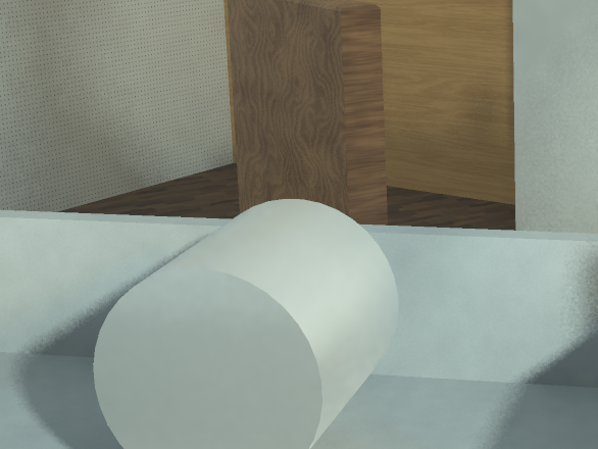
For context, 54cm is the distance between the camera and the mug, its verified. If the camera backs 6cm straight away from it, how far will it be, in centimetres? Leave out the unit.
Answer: 60
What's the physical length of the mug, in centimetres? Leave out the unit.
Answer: 13.3
